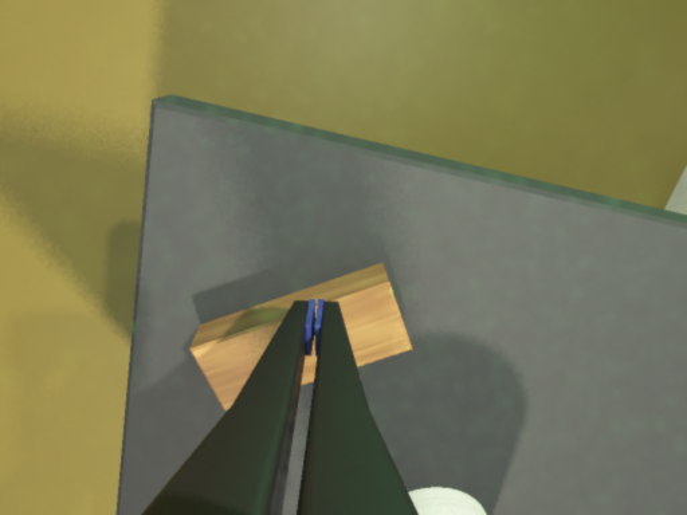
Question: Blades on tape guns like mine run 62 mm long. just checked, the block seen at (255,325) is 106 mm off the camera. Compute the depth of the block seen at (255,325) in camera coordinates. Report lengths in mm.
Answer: That's 106 mm.

